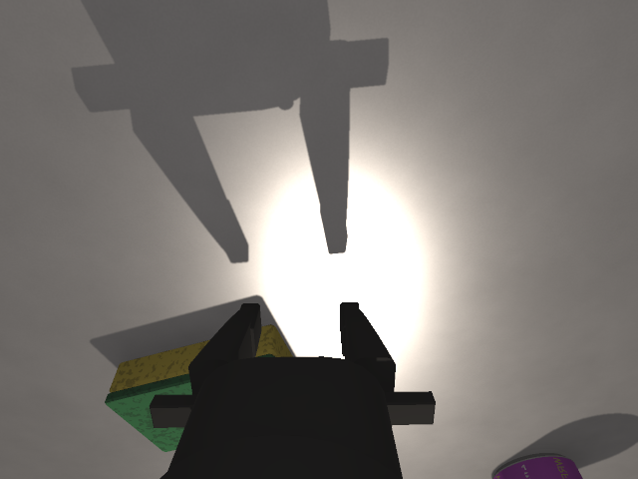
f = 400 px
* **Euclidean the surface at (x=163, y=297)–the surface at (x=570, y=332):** 24 centimetres.
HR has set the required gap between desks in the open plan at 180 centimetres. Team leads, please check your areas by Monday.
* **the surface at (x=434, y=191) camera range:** 18 centimetres.
